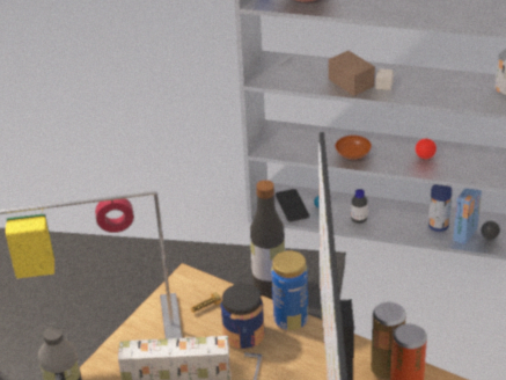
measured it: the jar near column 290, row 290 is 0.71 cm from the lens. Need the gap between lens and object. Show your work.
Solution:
0.71 cm can't be right, so I'll go by the picture.
Actual size ≈ 5.8 cm
Edges: (272, 290), (307, 290)
Size in the image = 307 - 272 = 35 px
Focal length ≈ 1140 px
Depth = focal length * actual size / size in the image = 1140 * 5.8 / 35 = 188.9 cm
